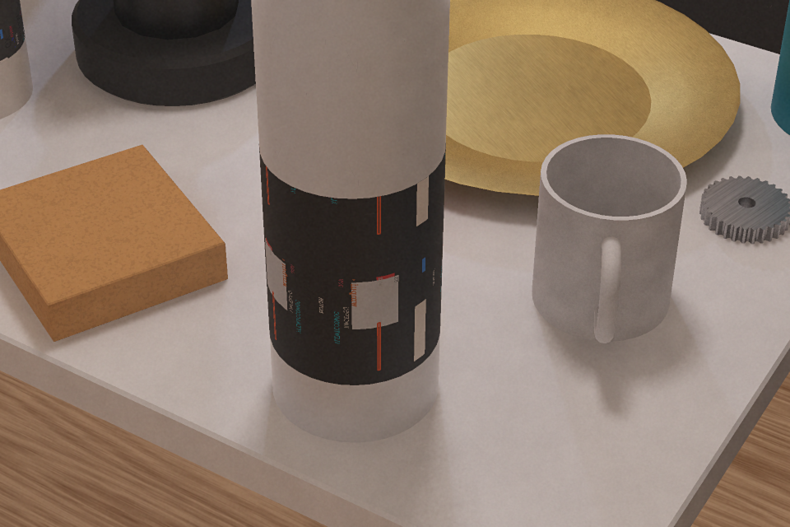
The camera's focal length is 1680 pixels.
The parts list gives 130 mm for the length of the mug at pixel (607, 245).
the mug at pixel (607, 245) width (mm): 87
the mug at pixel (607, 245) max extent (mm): 130
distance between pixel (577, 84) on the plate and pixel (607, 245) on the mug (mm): 309
